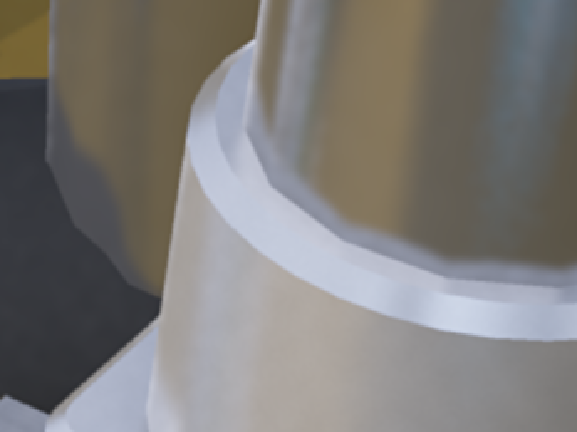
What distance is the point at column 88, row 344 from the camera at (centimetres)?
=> 103.4
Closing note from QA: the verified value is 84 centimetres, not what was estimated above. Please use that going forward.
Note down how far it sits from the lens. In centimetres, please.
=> 84
